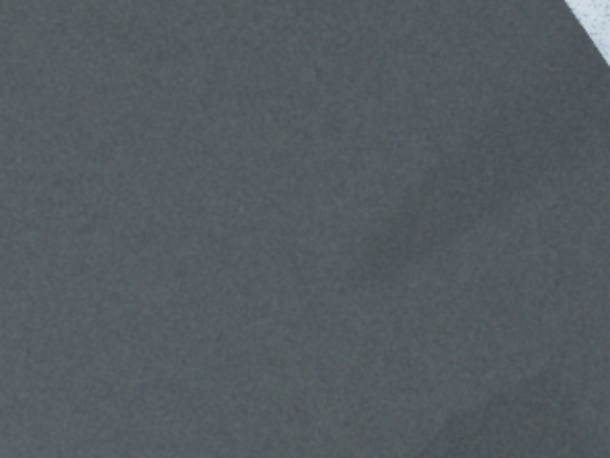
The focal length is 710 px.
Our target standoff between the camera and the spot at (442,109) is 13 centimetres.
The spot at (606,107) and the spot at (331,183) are 9 centimetres apart.
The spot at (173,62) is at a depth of 20 centimetres.
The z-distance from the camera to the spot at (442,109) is 22 centimetres.
